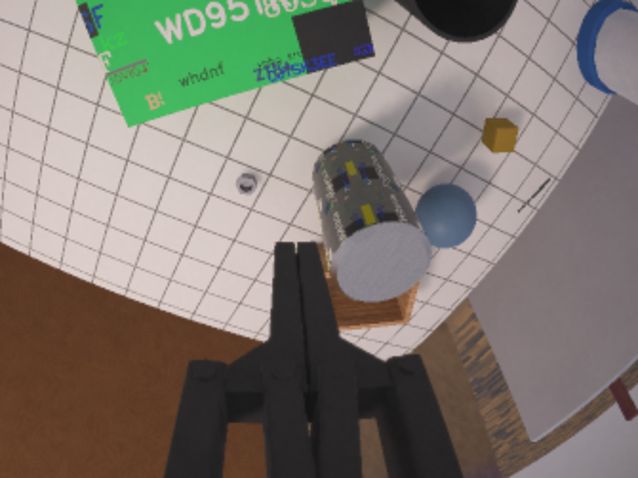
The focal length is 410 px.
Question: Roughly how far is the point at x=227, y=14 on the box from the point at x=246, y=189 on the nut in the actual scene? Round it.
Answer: 17 cm

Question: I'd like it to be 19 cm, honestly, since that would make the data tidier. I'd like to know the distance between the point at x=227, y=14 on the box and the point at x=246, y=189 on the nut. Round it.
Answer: 17 cm

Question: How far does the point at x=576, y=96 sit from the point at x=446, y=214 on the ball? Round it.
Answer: 18 cm

